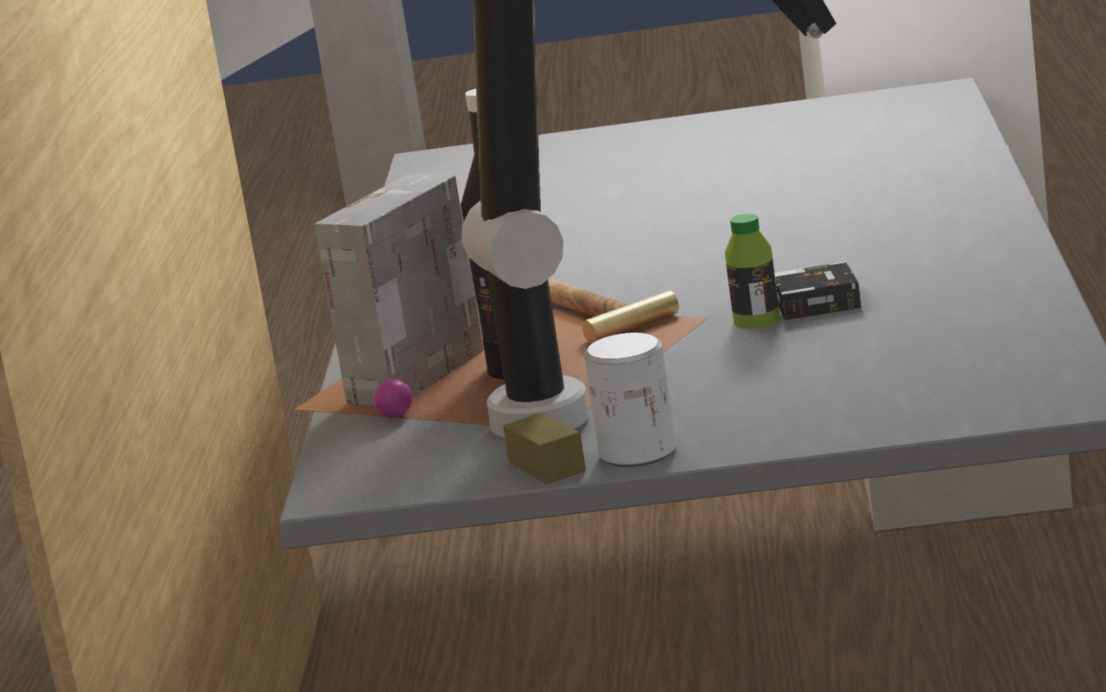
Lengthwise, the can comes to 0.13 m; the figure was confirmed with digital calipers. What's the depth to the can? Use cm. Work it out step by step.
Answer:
Physical span ≈ 13.0 cm (given)
Edge pixels: (620, 334), (639, 466)
Apparent span = √((639 − 620)² + (466 − 334)²) = 133 px
Focal length ≈ 2680 px
Depth = focal length × physical span ÷ apparent span = 2680 × 13.0 ÷ 133 = 262.0 cm
